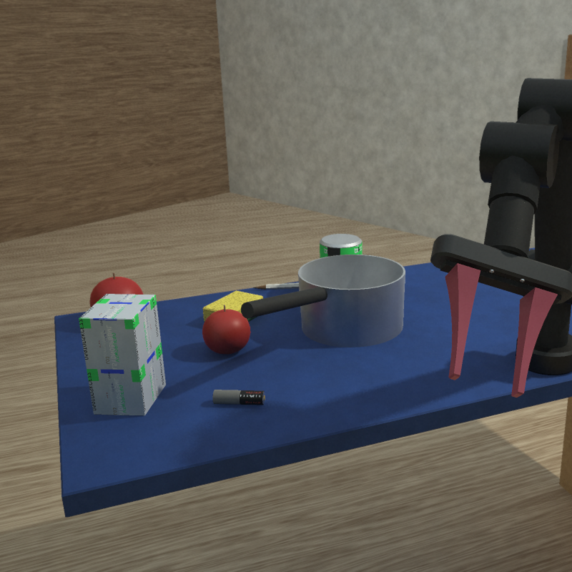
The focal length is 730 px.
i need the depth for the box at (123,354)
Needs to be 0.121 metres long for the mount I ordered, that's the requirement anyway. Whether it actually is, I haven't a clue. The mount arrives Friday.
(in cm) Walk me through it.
Real span ≈ 15.5 cm
Edges: (115, 294), (129, 415)
Span in pixels = sqrt((129 - 115)^2 + (415 - 294)^2) = 122 px
Distance from the camera = focal length * real span / span in pixels = 730 * 15.5 / 122 = 92.7 cm
